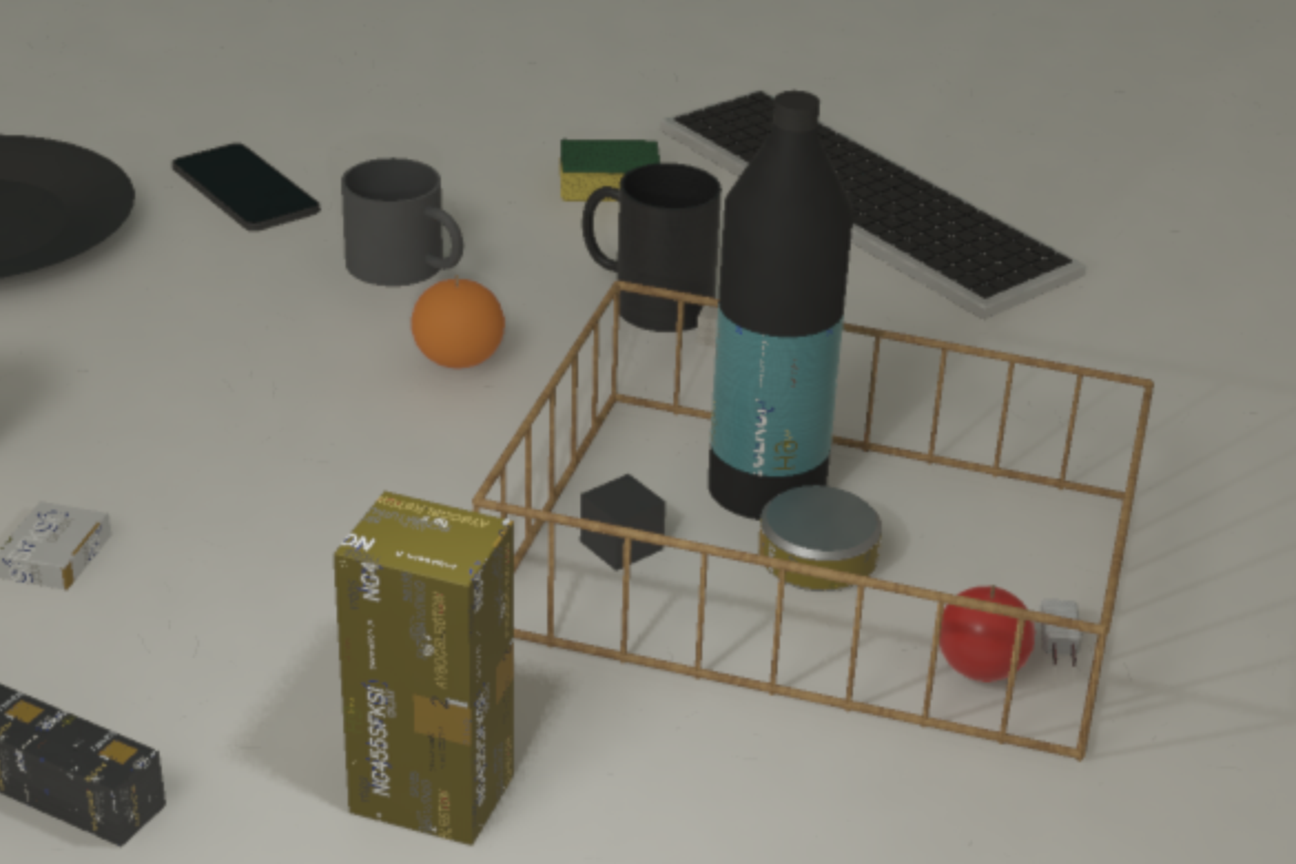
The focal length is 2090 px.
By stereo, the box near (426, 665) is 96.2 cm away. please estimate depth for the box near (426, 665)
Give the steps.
Depth ~ 96.2 cm (from the question)
There's nothing to calculate: the depth is 96.2 cm.
